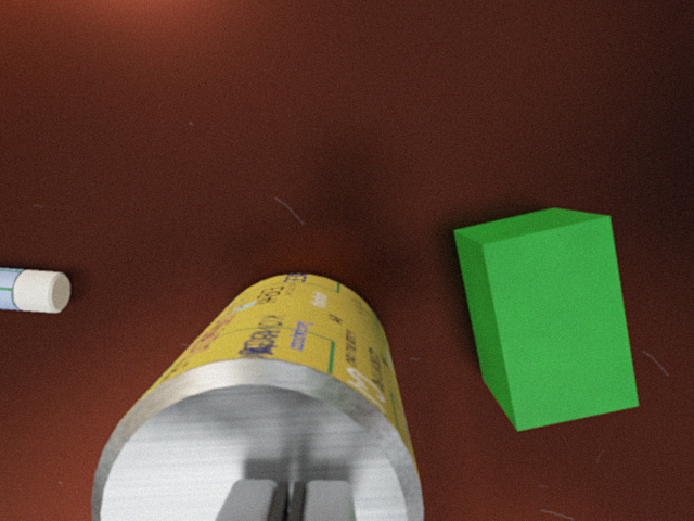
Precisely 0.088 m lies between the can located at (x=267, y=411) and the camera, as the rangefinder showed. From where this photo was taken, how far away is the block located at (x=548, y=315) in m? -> ~0.137 m
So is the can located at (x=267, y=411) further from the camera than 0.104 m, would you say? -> no
